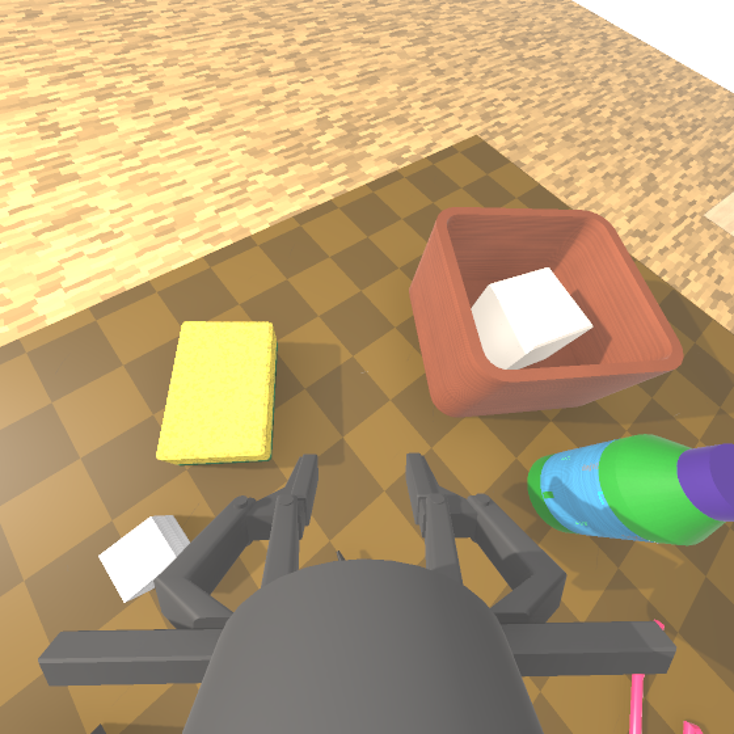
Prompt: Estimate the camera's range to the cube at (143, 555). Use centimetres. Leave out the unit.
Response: 15.7

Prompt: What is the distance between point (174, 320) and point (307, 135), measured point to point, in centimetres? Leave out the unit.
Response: 189.4

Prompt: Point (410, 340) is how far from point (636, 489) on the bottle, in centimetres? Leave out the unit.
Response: 16.4

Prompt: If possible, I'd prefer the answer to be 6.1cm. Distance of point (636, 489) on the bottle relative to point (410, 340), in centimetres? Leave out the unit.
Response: 16.4

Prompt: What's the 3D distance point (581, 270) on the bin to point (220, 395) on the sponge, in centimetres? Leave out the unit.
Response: 28.7

